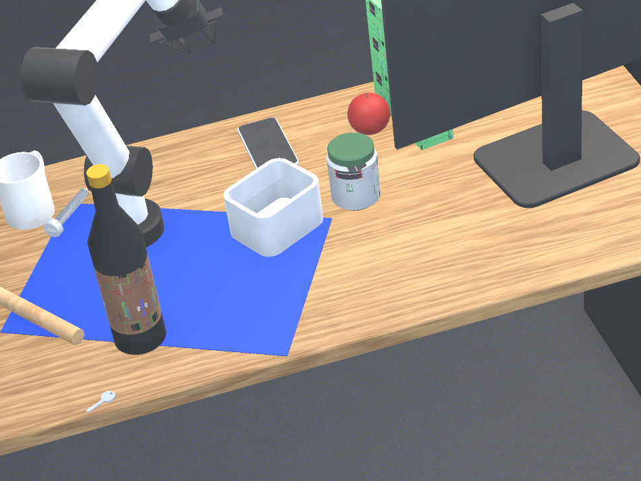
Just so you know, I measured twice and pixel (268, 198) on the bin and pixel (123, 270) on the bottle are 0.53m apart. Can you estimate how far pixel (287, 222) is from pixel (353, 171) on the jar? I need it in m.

roughly 0.18m

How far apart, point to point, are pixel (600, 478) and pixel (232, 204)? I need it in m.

roughly 1.34m

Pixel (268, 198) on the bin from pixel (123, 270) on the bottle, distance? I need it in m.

0.53m

